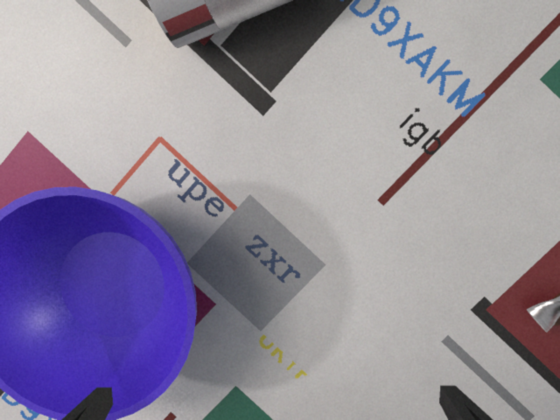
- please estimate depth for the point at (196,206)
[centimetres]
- It's about 20.4 centimetres away.
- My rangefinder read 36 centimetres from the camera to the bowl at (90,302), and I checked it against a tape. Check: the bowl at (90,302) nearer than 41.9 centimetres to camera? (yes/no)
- Yes.
